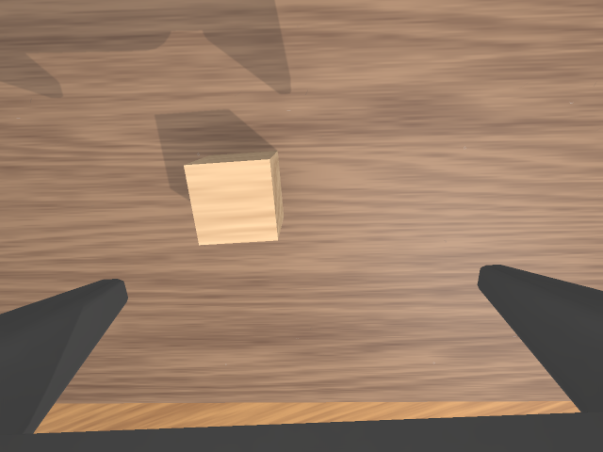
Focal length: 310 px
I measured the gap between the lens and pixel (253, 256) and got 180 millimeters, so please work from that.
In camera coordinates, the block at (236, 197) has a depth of 132 millimeters.
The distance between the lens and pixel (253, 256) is 180 millimeters.
